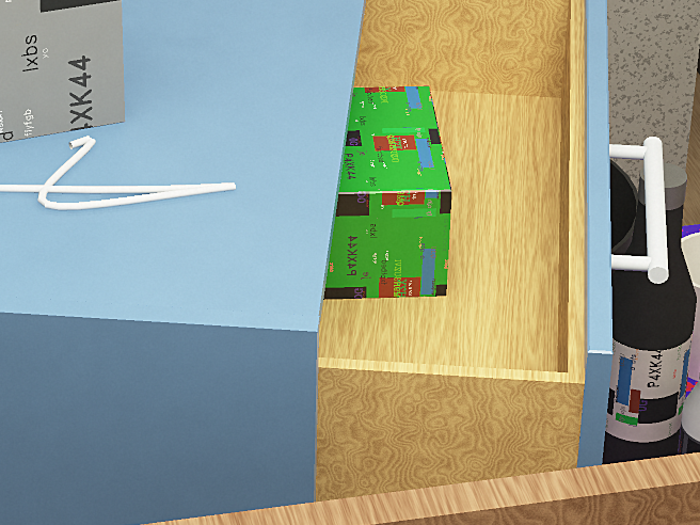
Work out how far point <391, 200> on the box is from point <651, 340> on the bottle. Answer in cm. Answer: 32.6 centimeters
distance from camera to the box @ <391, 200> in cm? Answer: 144.1 centimeters
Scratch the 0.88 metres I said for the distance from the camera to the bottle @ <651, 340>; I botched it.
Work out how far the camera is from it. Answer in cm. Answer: 170.4 centimeters
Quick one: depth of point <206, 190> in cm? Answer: 133.1 centimeters
